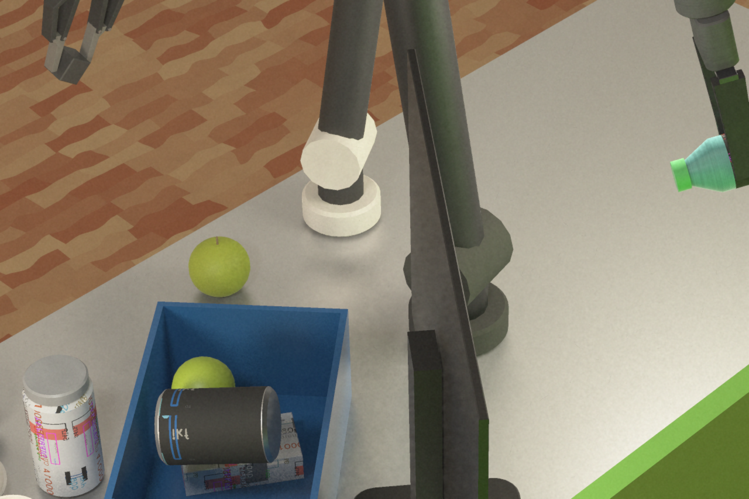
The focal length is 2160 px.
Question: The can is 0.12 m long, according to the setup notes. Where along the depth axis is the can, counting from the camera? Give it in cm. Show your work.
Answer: Real span = 12.0 cm (as stated)
Endpoints: (154, 427), (281, 424)
Span in the image = √((281 − 154)² + (427 − 424)²) = 127 px
Distance from the camera = focal length × real span / span in the image = 2160 × 12.0 / 127 = 204.1 cm
